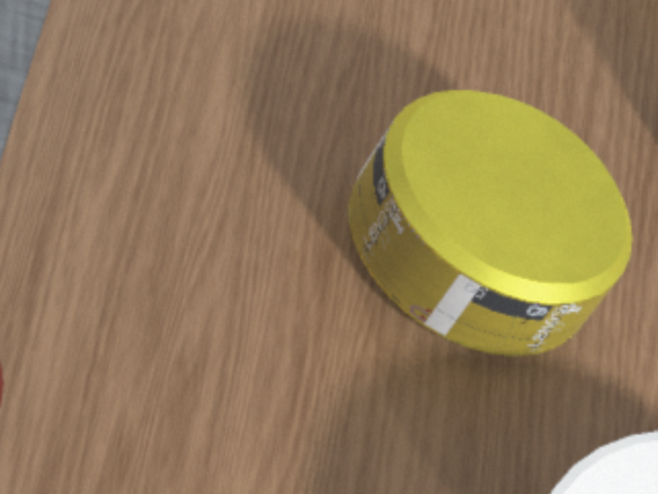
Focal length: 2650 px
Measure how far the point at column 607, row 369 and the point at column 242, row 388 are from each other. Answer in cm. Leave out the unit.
13.2
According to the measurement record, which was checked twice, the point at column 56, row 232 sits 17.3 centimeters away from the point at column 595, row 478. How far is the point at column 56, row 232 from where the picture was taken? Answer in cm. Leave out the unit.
78.2
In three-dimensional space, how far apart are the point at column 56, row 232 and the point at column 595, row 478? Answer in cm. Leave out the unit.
17.3
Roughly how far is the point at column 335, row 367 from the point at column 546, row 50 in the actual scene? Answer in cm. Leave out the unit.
18.9
